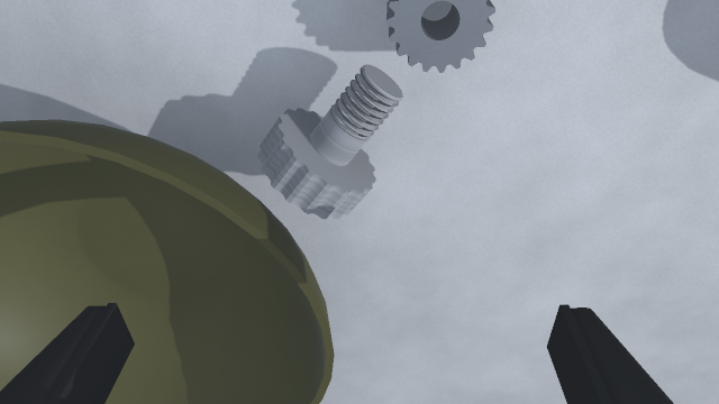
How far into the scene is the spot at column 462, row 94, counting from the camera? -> Roughly 16.4 cm from the viewpoint.
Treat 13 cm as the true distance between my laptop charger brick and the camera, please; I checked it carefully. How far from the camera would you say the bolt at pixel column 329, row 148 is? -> I'd say 14.9 cm.
